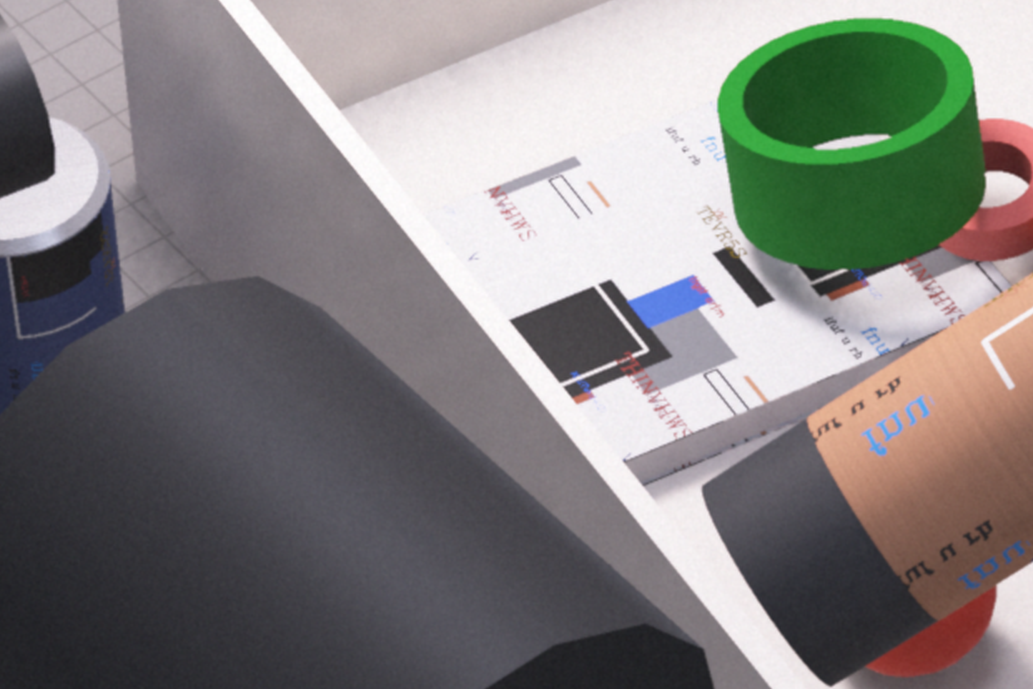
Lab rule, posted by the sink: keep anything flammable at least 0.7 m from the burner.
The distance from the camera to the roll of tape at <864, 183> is 1.53 m.
